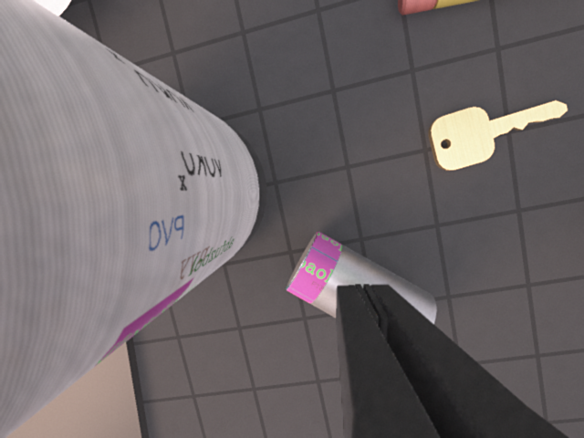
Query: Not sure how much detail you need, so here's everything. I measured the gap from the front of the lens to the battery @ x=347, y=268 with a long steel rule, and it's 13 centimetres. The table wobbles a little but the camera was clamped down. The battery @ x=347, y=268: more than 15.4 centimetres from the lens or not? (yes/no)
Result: No.
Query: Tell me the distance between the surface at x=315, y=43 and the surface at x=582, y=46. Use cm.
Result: 13 centimetres.
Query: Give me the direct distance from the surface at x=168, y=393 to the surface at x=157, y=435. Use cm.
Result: 3.3 centimetres.
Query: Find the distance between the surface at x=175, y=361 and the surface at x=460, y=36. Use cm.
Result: 24.8 centimetres.
